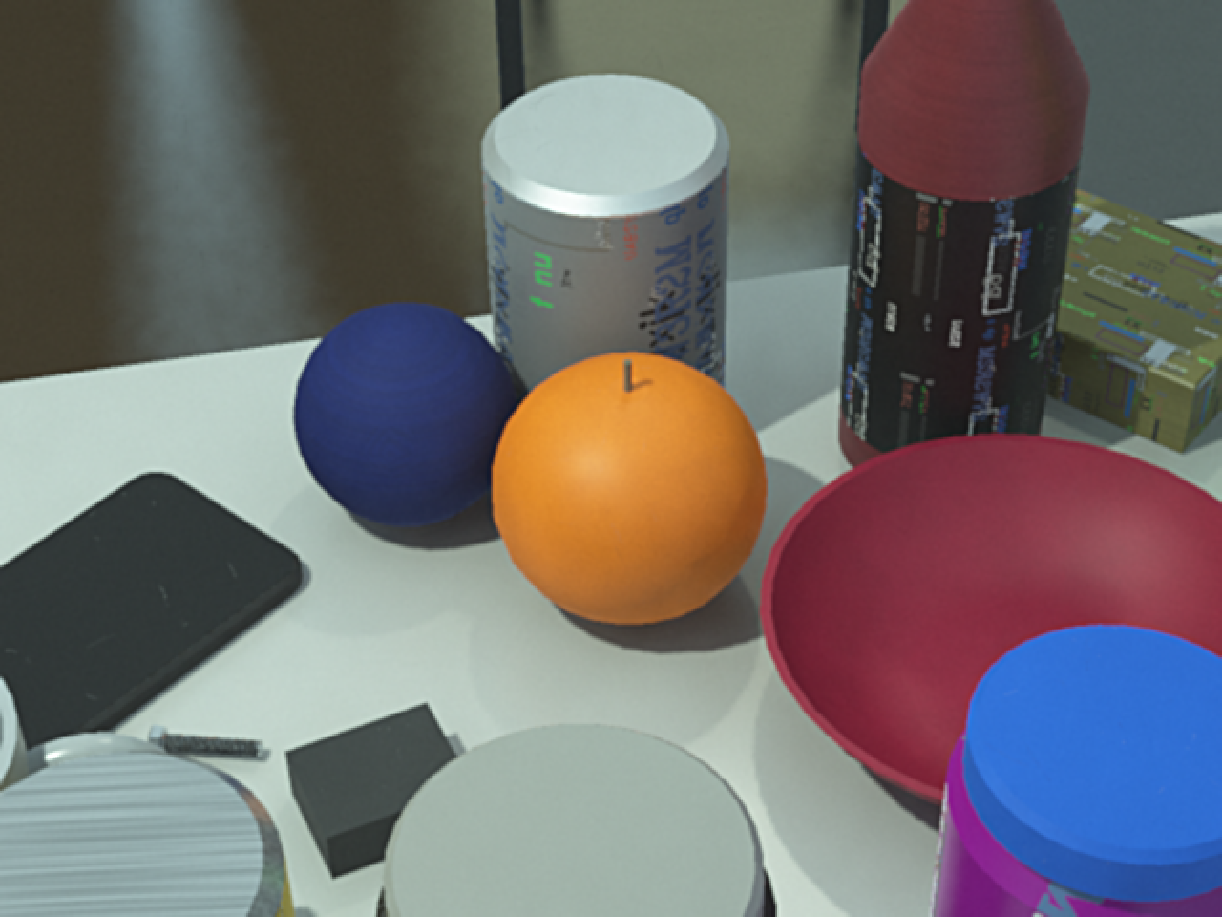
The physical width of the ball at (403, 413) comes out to 2.5 inches.
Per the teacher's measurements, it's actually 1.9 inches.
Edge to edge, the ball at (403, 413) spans 1.9 inches.
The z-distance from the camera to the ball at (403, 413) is 19.7 inches.
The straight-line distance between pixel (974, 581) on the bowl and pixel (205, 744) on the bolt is 7 inches.
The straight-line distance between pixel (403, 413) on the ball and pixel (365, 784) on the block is 3.5 inches.
